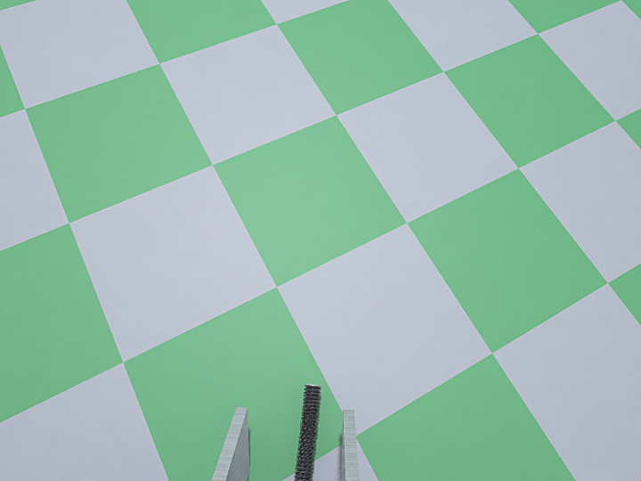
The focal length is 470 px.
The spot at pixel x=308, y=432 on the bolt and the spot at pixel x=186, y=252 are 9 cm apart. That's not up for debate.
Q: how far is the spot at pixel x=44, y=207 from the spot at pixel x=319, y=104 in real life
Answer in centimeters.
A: 13.7
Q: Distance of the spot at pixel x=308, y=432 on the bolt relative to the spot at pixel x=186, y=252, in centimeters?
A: 9
